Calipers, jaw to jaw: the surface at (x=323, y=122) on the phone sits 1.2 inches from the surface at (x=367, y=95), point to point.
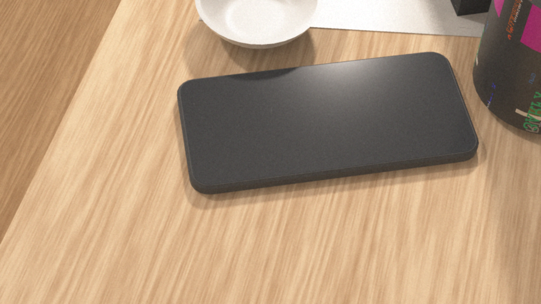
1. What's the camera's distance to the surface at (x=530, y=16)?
18.4 inches
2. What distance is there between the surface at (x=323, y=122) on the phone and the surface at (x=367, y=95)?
1.2 inches
